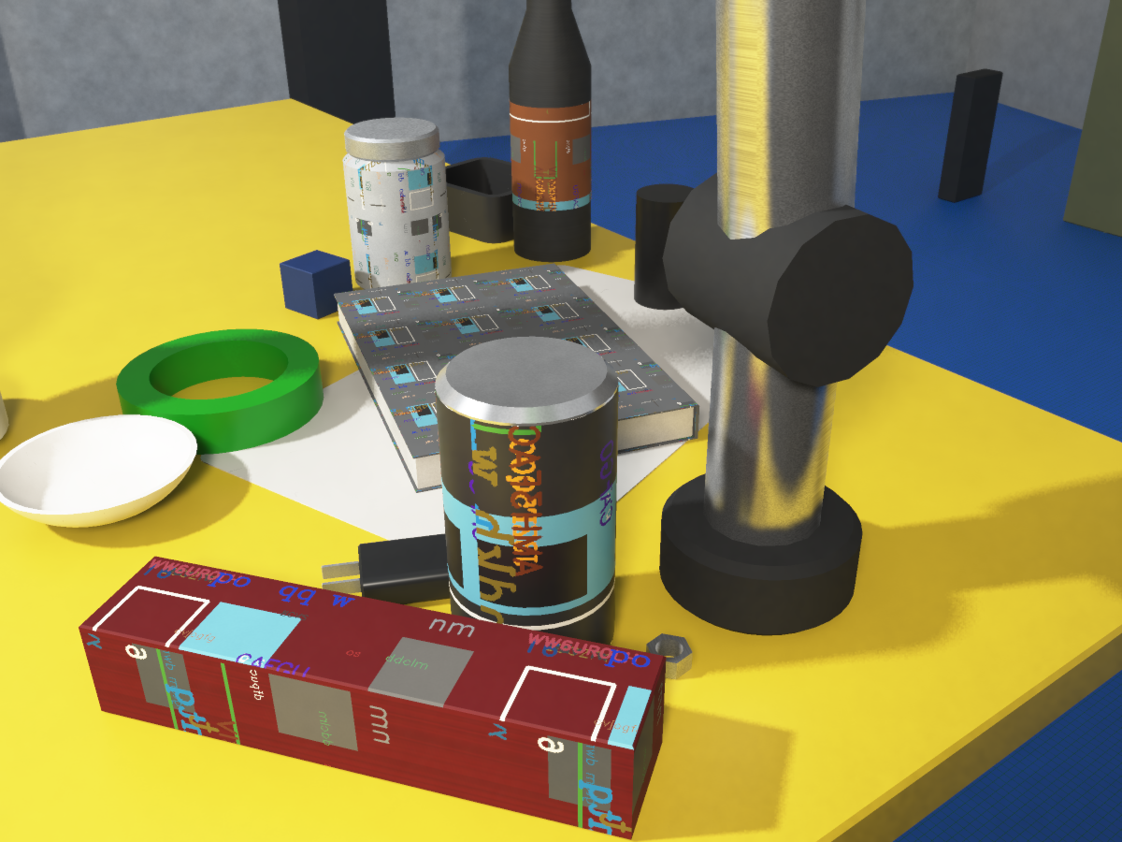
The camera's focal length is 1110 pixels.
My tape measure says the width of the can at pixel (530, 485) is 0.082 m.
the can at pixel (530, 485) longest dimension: 0.14 m
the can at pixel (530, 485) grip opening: 0.082 m
